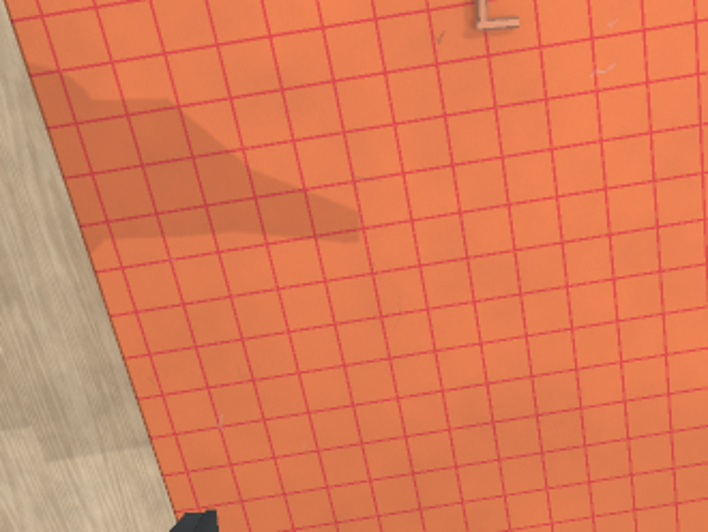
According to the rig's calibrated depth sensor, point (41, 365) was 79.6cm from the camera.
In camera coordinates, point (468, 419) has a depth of 21.3cm.
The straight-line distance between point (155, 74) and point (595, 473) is 16.4cm.
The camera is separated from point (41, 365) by 79.6cm.
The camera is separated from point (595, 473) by 21.7cm.
